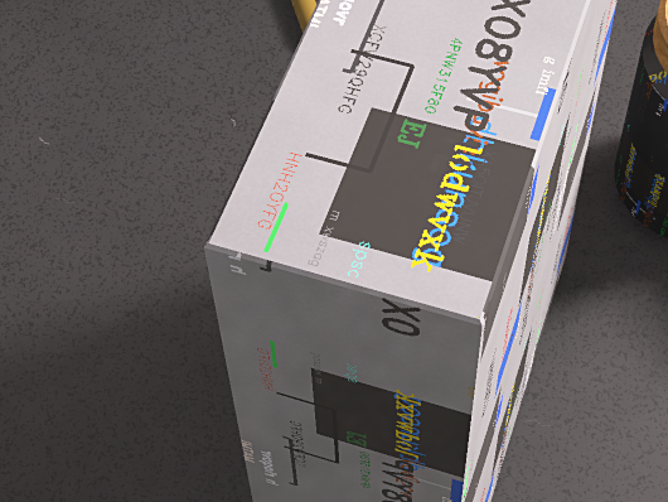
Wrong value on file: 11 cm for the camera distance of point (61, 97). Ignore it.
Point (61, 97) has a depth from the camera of 58 cm.
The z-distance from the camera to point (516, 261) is 31 cm.
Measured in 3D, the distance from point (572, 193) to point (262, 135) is 19 cm.
